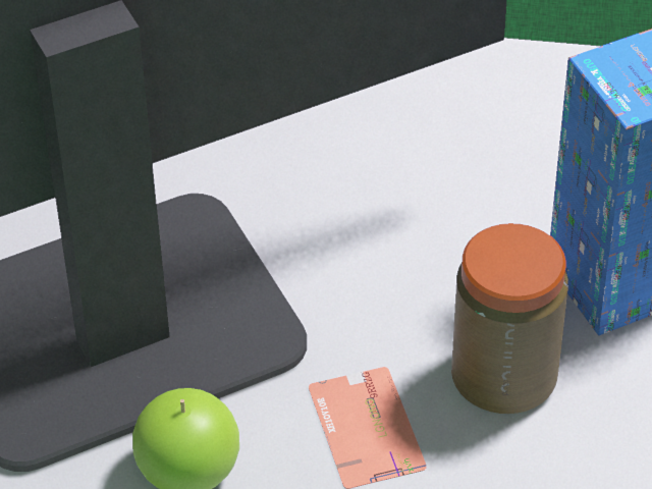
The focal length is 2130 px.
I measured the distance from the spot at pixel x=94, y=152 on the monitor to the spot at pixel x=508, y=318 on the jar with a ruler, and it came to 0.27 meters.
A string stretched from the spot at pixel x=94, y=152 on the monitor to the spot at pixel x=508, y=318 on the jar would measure 0.27 meters.
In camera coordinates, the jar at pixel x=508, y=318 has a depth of 1.3 meters.
